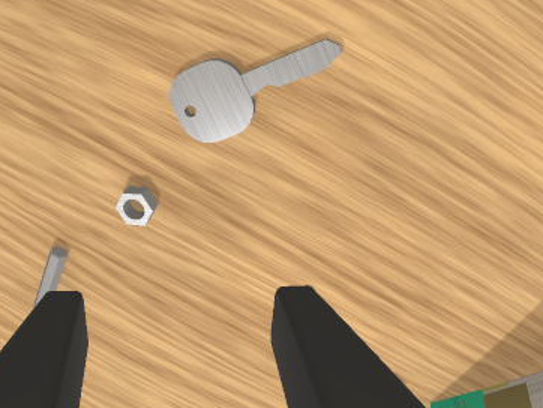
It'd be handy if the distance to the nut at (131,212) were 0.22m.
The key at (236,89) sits 0.17m from the camera.
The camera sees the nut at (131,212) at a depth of 0.2m.
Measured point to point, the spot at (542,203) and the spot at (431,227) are 0.04m apart.
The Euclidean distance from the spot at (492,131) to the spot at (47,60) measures 0.16m.
